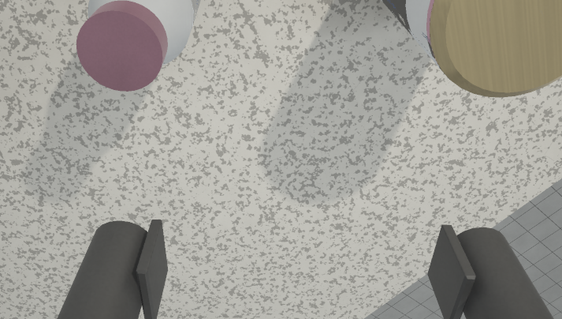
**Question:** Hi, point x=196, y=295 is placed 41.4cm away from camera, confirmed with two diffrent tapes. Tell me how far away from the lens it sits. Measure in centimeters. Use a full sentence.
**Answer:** The range from the camera to point x=196, y=295 is 41.4cm.

